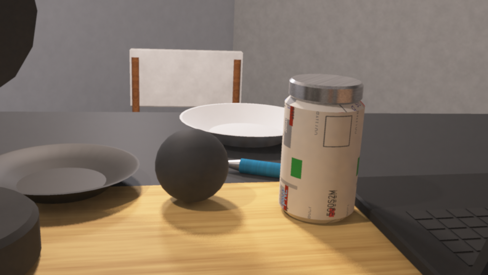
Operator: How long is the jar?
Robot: 127 mm
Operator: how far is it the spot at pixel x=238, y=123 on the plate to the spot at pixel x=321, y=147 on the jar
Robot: 329 mm
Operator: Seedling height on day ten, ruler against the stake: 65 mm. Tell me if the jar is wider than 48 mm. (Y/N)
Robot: Y
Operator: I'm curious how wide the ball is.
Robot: 64 mm
